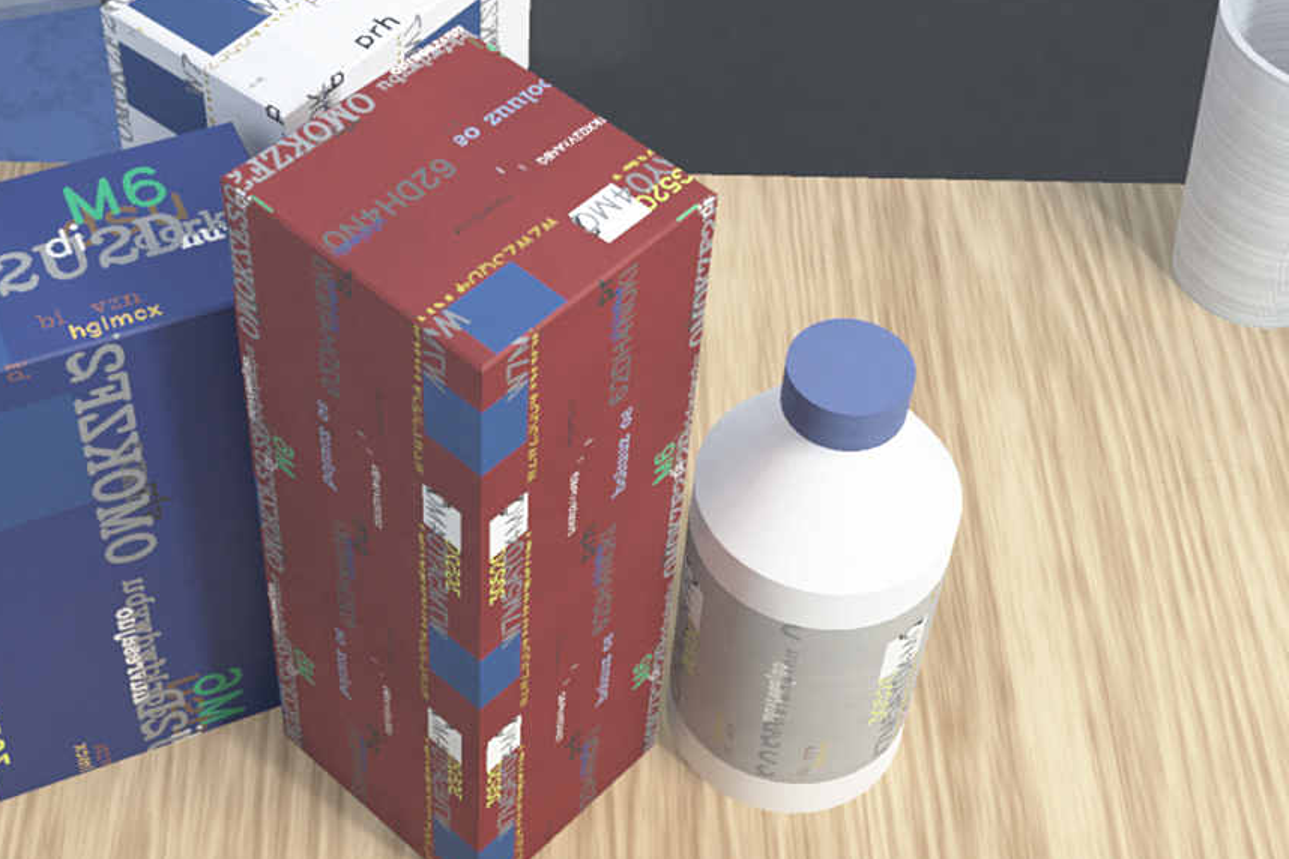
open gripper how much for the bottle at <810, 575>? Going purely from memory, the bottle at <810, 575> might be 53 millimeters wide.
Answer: Approximately 63 millimeters
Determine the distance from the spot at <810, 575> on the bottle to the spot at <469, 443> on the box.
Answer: Approximately 119 millimeters
